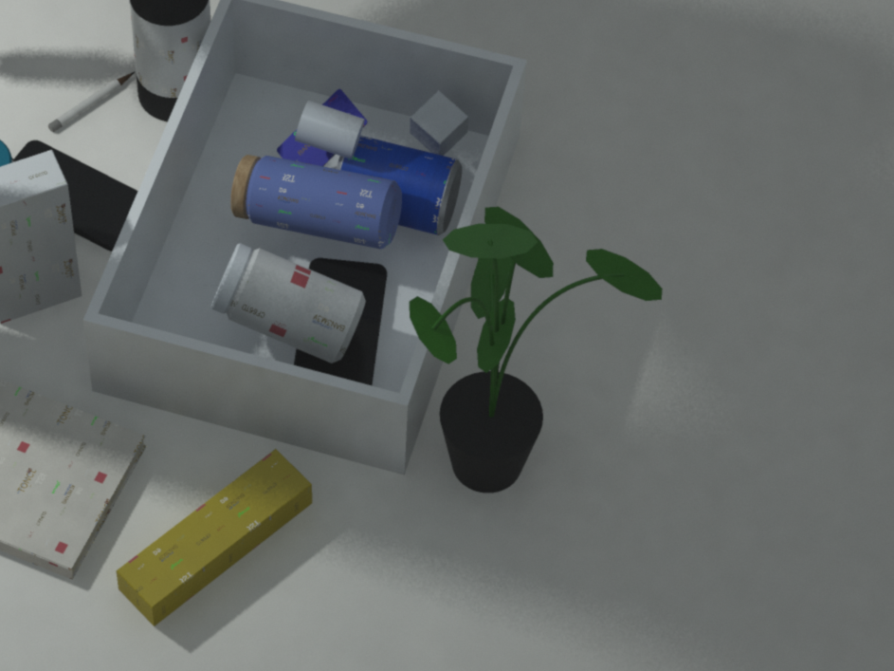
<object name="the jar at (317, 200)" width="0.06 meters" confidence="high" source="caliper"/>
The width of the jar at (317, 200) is 0.06 meters.
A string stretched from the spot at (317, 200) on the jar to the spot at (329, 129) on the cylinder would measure 0.07 meters.
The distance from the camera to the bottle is 2.47 meters.
